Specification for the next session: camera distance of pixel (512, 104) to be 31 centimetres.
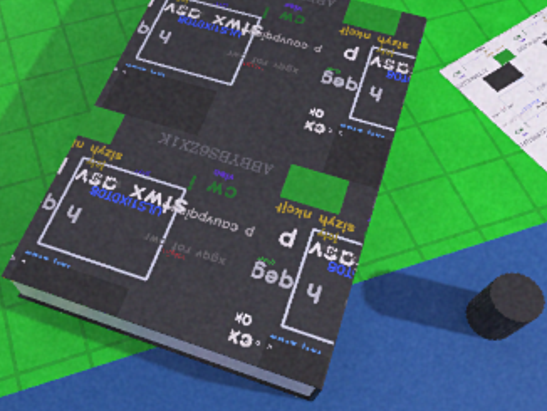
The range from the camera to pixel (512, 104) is 39 centimetres.
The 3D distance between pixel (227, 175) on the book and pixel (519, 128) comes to 19 centimetres.
